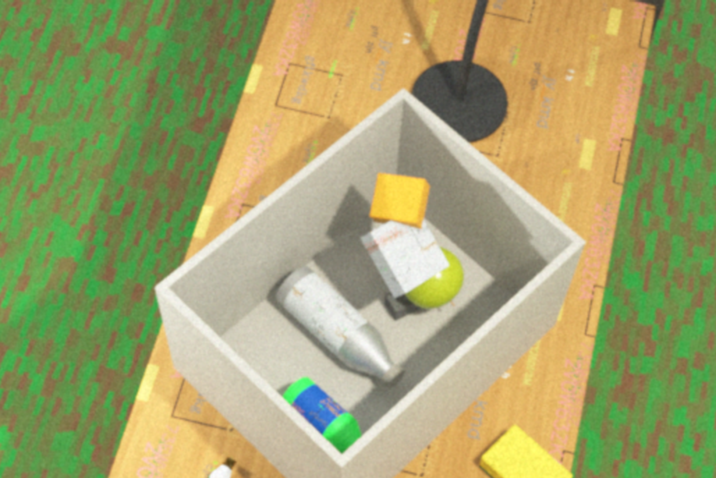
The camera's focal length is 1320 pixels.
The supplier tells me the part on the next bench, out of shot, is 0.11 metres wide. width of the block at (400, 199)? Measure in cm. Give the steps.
Depth ≈ 158.5 cm
Edges: (373, 197), (426, 204)
Size in pixels = √((426 − 373)² + (204 − 197)²) = 53 px
True size = depth × size in pixels / focal length = 158.5 × 53 / 1320 = 6.4 cm
